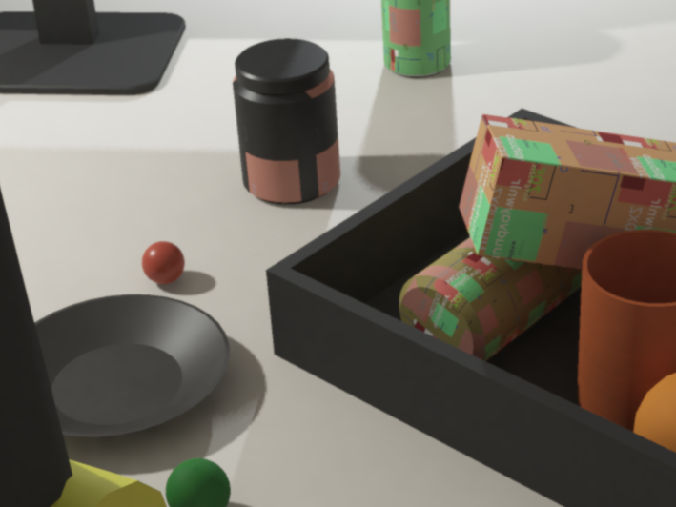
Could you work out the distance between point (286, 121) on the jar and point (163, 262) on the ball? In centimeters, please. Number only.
15.9
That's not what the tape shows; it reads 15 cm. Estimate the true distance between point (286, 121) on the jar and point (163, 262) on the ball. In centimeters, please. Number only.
15
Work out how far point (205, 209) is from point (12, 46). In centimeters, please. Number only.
36.1
